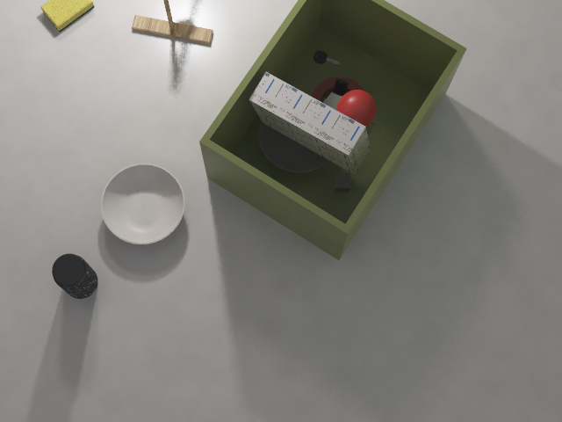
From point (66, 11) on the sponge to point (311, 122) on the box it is 2 feet.
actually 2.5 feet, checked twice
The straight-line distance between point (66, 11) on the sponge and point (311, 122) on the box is 2.5 feet.
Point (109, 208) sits 7.9 feet from the camera.
